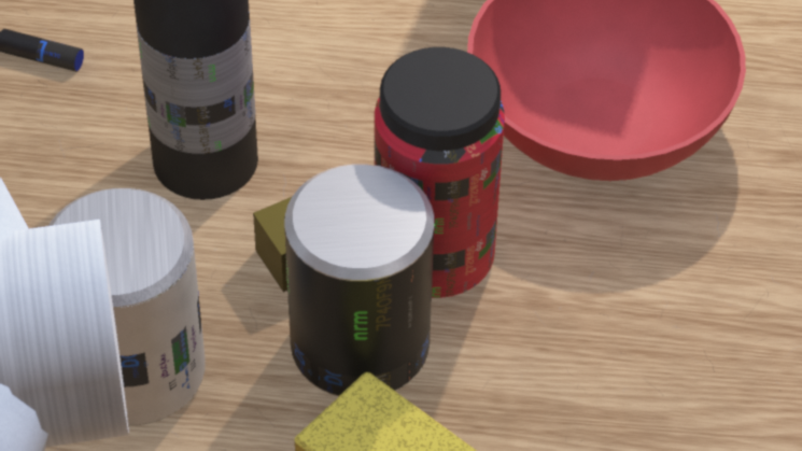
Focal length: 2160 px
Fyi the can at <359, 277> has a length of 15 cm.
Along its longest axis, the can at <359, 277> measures 15 cm.
